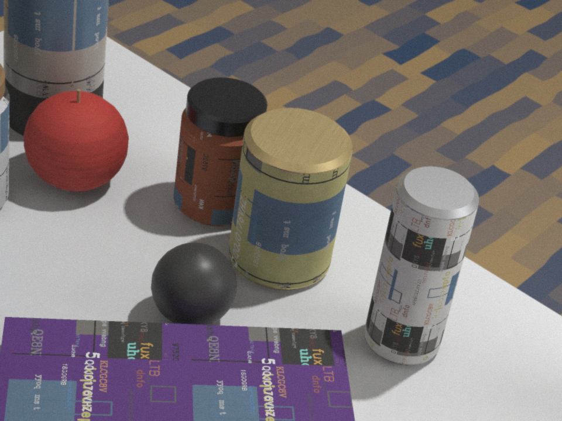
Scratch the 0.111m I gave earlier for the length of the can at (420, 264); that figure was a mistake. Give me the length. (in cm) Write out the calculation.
Distance from the camera ≈ 89.5 cm
Endpoints: (395, 363), (443, 168)
Apparent size = √((443 − 395)² + (363 − 168)²) = 201 px
Focal length ≈ 1370 px
Actual size = distance from the camera × apparent size / focal length = 89.5 × 201 / 1370 = 13.1 cm
